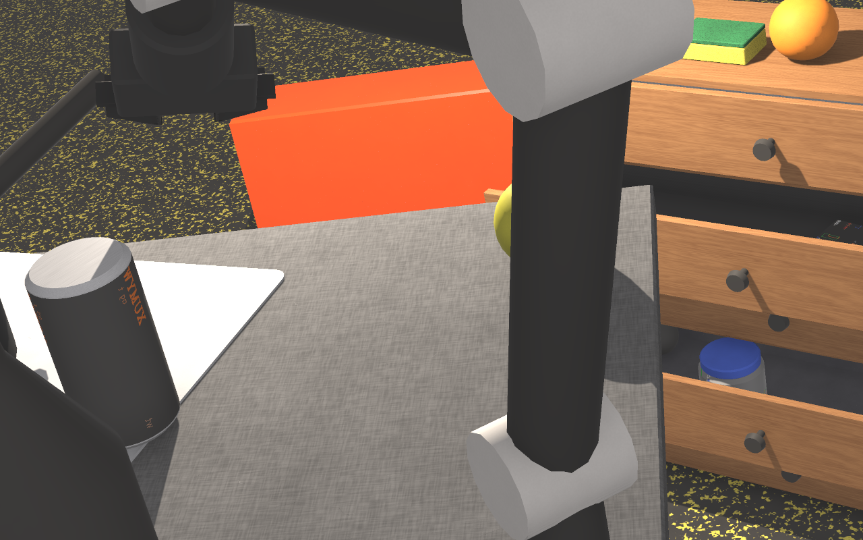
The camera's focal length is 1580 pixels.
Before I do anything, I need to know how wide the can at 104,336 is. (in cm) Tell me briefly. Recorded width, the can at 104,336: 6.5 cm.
6.5 cm
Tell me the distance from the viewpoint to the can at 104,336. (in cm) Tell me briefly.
It's 95.1 cm away.
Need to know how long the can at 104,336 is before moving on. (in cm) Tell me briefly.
13.4 cm.
